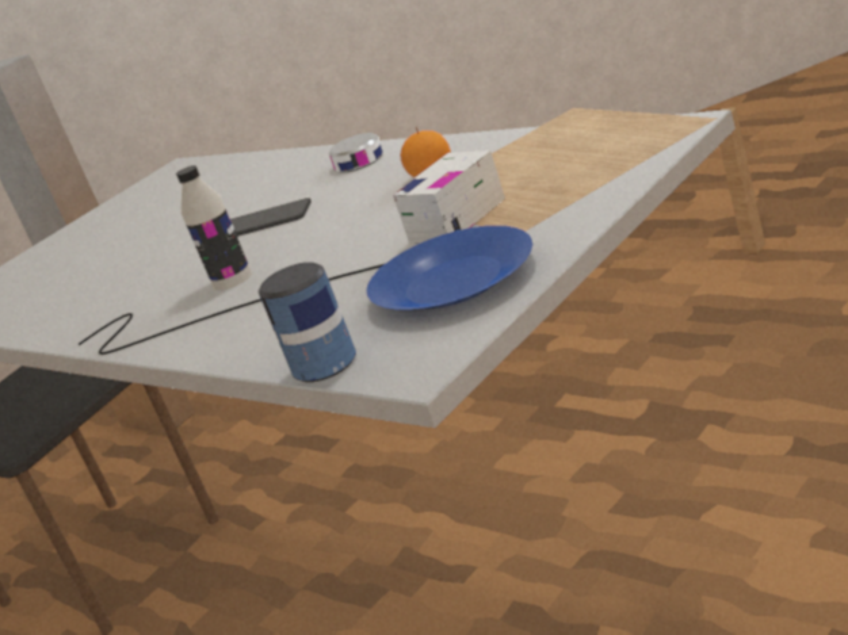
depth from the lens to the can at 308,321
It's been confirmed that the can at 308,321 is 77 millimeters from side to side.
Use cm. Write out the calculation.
Actual span ≈ 7.7 cm (given)
Edge pixels: (275, 335), (339, 309)
Span in the image = √((339 - 275)² + (335 - 309)²) = 69 px
Focal length ≈ 1140 px
Depth = focal length × actual span / span in the image = 1140 × 7.7 / 69 = 127.2 cm
